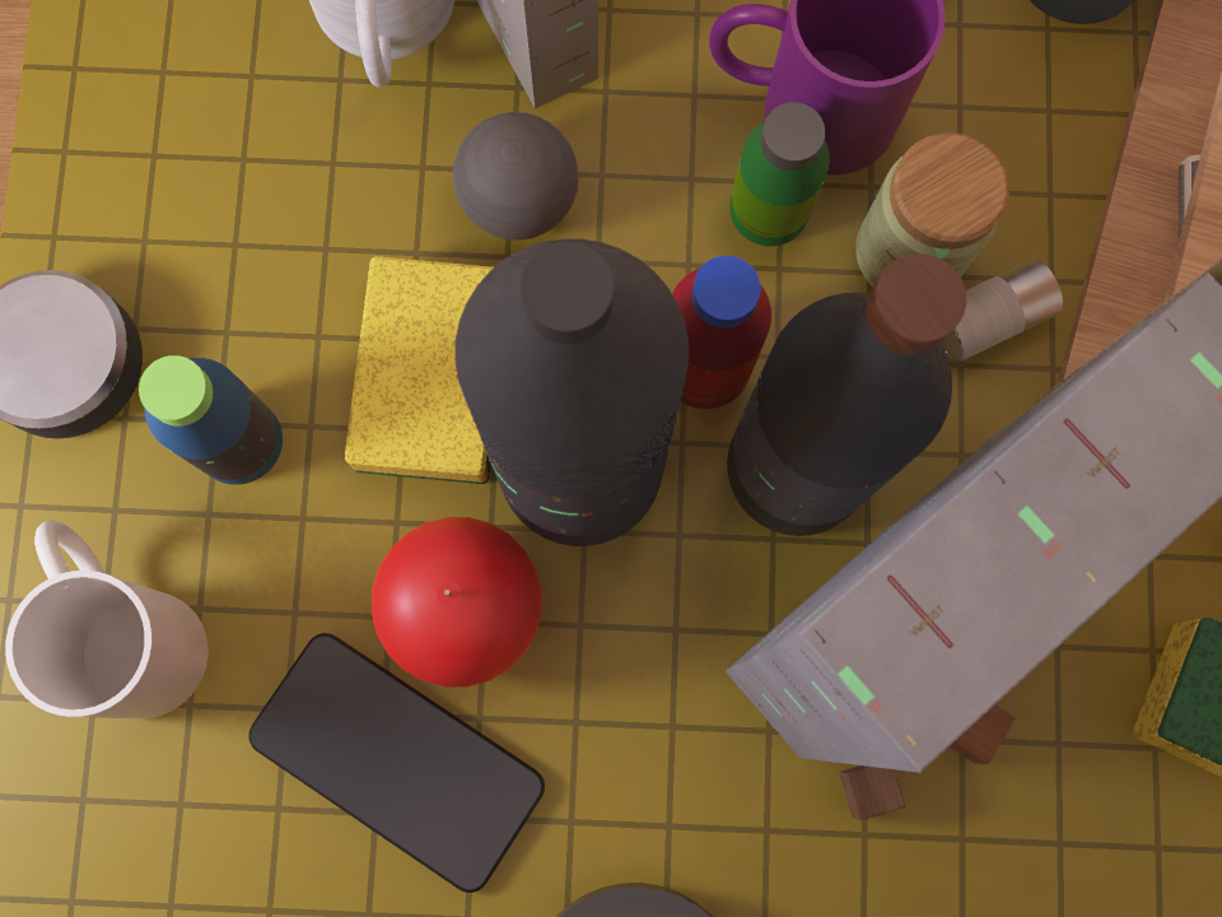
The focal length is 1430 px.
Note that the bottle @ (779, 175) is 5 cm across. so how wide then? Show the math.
Physical size = 5.0 cm (your figure)
No estimate is needed, so the answer is 5.0 cm.
